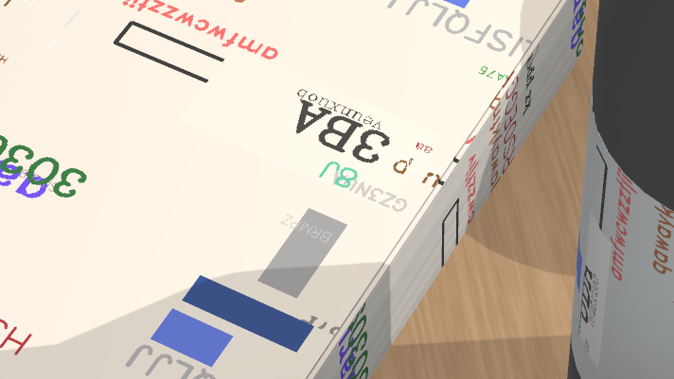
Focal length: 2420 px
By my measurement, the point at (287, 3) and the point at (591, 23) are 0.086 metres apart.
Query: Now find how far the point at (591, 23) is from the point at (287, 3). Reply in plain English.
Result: It comes to 0.086 metres.
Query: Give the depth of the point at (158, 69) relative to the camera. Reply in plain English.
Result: 0.57 metres.
